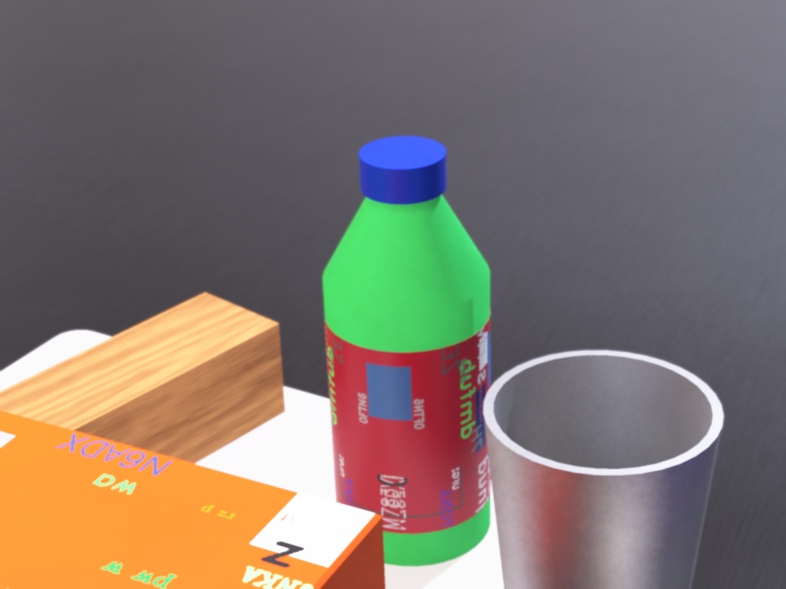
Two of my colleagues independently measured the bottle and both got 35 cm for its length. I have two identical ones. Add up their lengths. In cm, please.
Going by the figure you gave, it's 70 cm.

